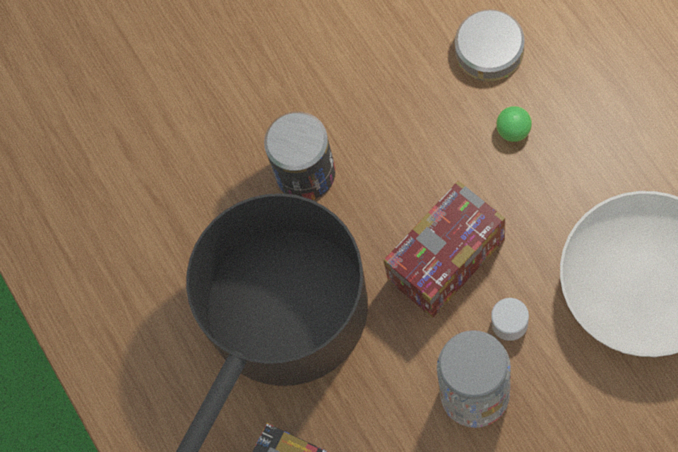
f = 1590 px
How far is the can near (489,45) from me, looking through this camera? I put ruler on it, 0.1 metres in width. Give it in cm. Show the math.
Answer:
Real size = 10.0 cm (from the question)
Opposite edges: (455, 45), (524, 45)
Apparent size = 524 - 455 = 69 px
Depth = focal length * real size / apparent size = 1590 * 10.0 / 69 = 230.4 cm
